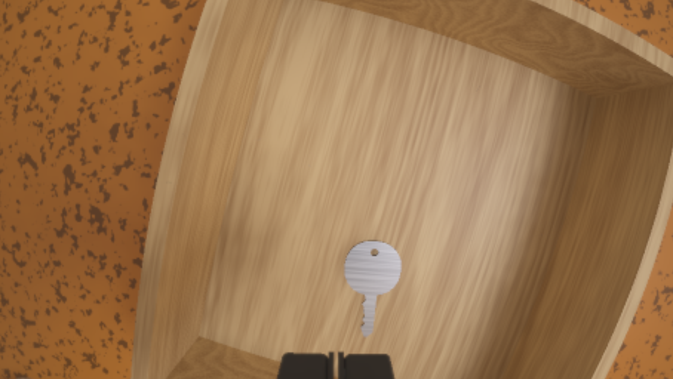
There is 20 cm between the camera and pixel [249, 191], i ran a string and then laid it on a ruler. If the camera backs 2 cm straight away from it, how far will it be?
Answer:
22 cm
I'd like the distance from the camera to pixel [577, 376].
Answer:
14 cm
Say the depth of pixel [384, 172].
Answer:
20 cm
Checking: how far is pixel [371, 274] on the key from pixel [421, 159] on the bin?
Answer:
6 cm
